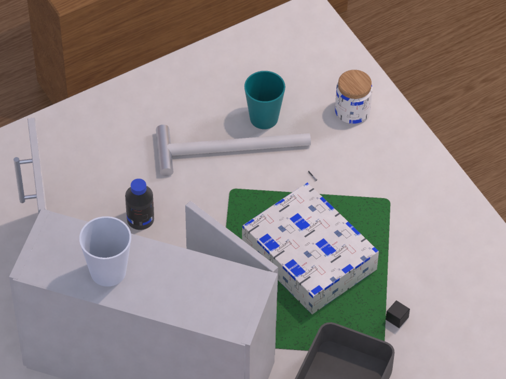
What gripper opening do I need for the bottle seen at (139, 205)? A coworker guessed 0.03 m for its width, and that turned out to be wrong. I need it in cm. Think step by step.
Depth ≈ 385.2 cm
Opposite edges: (125, 205), (153, 203)
Span in pixels = sqrt((153 - 125)^2 + (205 - 203)^2) = 28 px
Focal length ≈ 2000 px
Actual span = depth * span in pixels / focal length = 385.2 * 28 / 2000 = 5.4 cm
